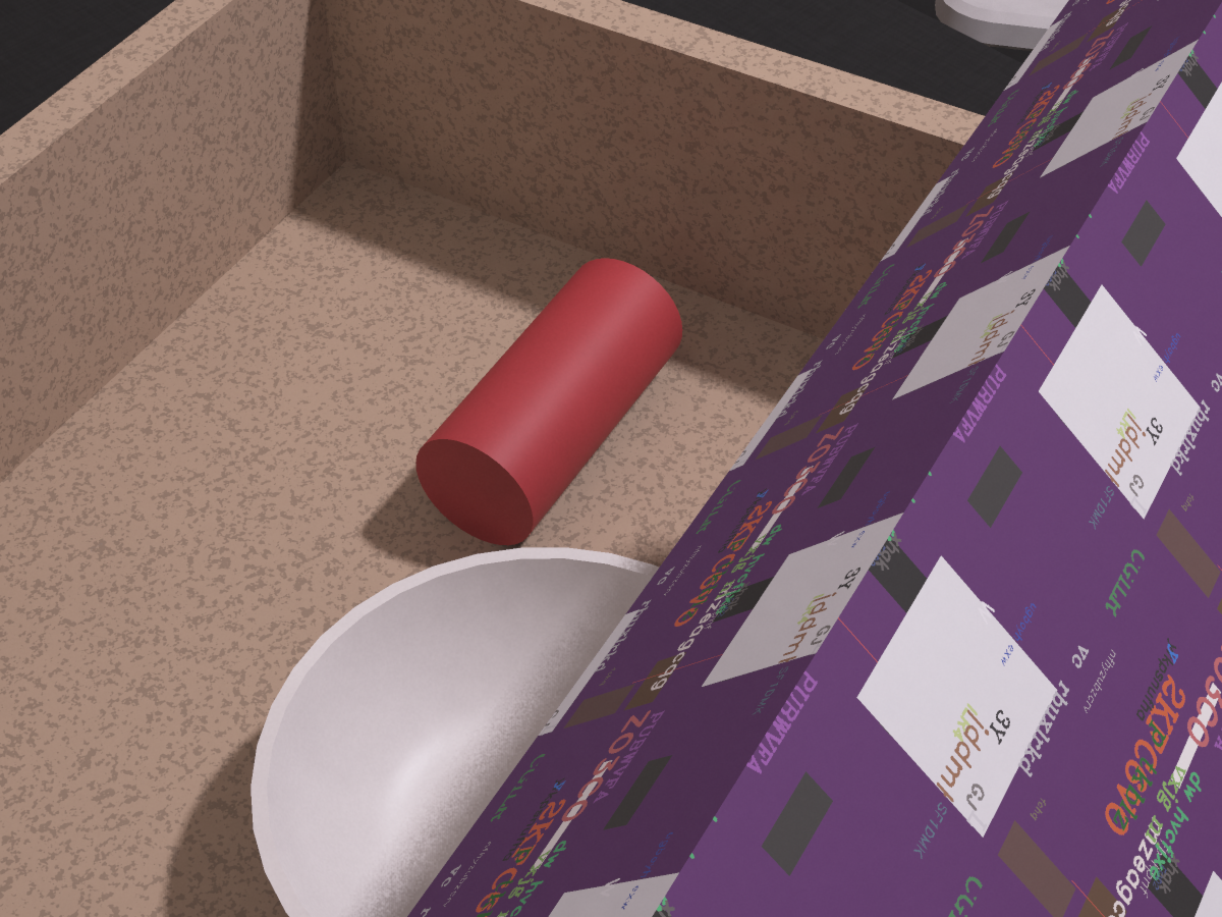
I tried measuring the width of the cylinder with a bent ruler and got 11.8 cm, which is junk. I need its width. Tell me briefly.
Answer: Probably around 3 cm.
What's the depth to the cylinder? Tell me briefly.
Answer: Maybe 42.2 cm.
